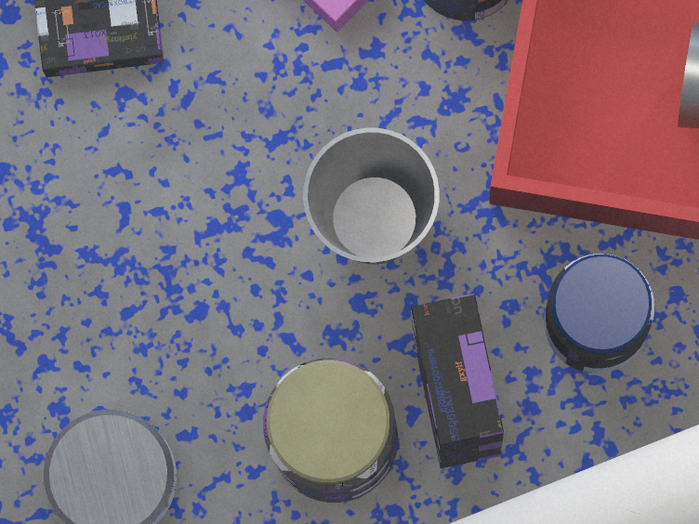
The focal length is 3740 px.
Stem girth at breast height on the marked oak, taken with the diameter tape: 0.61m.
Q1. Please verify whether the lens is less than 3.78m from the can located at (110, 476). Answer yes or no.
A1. yes

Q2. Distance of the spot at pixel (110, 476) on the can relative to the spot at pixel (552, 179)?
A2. 0.35m

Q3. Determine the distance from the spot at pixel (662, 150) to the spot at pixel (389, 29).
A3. 0.2m

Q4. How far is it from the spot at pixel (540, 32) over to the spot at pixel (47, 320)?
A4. 0.38m

